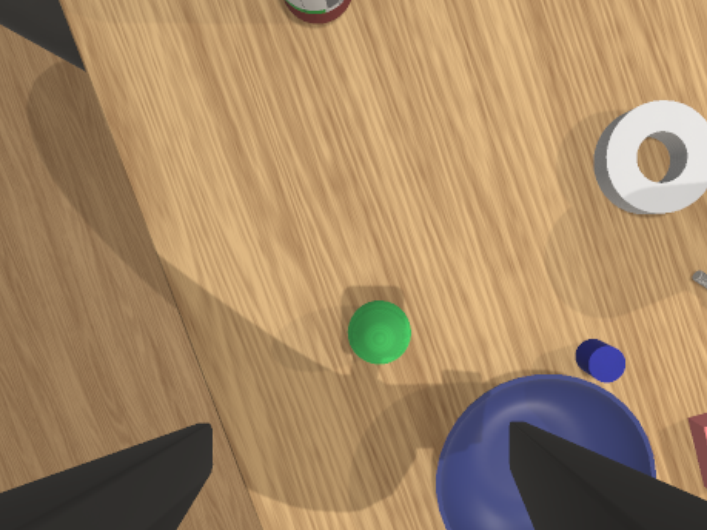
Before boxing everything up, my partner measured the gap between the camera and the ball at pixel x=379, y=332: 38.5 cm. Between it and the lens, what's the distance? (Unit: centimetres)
38.5 cm.
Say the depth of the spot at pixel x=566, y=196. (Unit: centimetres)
About 42.1 cm.
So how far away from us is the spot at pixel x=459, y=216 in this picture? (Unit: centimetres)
About 42.7 cm.
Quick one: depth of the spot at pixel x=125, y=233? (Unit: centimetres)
About 130 cm.
